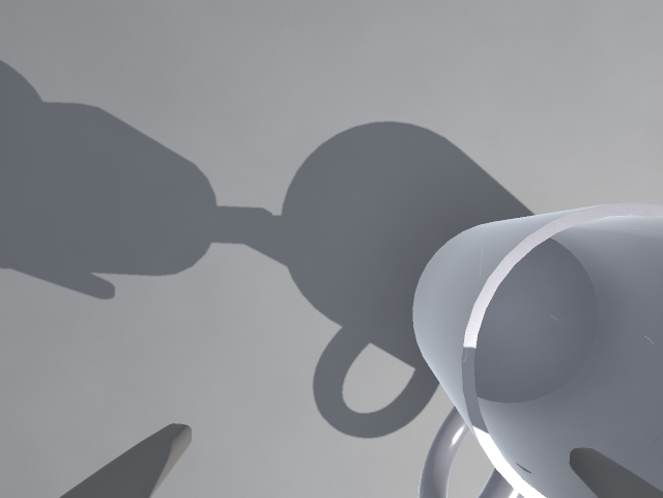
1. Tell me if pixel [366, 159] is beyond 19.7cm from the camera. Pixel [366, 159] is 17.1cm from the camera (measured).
Nope.
